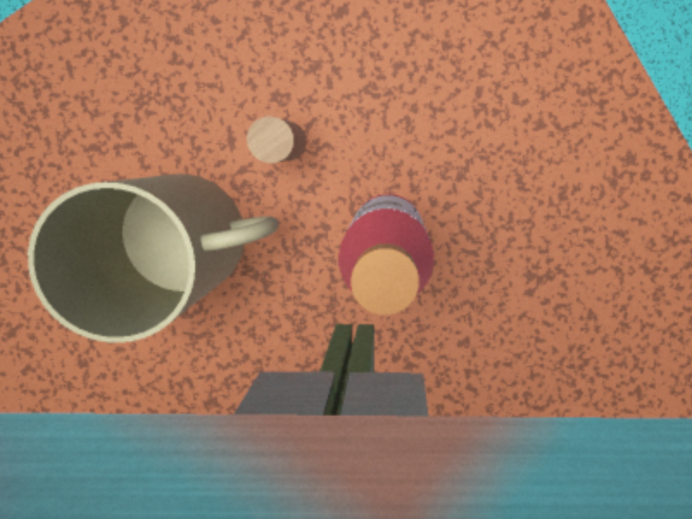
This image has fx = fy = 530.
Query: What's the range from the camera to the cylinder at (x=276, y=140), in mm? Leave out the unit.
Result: 333
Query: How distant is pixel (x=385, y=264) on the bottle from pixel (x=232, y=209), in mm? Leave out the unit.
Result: 183
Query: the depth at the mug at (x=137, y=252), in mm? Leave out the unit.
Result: 406
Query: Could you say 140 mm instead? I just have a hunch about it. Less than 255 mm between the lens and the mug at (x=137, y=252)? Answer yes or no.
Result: no
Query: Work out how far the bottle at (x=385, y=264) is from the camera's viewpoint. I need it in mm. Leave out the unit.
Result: 233
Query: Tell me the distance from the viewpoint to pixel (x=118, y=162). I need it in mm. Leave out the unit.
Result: 397
